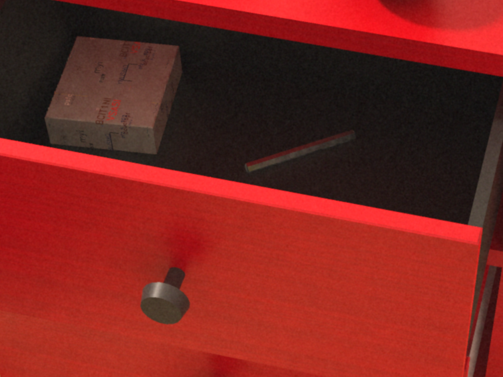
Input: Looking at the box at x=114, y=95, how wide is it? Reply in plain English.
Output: It measures about 80 mm.
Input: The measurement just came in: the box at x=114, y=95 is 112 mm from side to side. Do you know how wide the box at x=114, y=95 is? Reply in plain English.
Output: 112 mm
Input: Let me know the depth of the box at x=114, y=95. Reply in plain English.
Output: The camera is 1266 mm from the box at x=114, y=95.
